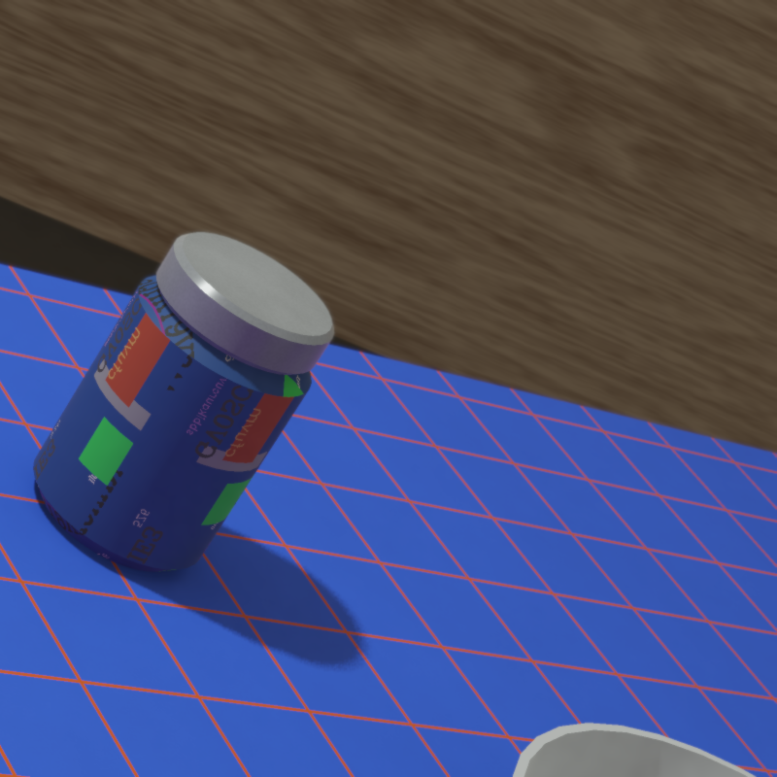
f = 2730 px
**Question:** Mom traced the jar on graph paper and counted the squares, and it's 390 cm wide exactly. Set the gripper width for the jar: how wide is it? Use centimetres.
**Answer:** About 6 cm, going by the photo. Is 390 cm a typo?

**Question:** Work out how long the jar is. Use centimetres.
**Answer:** Approximately 10.7 cm.

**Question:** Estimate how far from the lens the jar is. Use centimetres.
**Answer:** Approximately 82 cm.

